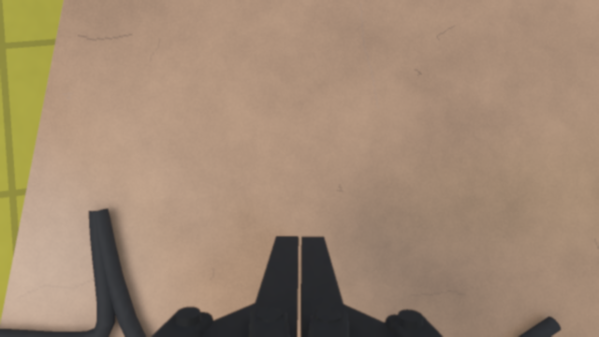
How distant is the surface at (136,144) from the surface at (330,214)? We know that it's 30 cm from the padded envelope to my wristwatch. approx 8.4 cm
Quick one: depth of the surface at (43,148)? Approximately 17.1 cm.
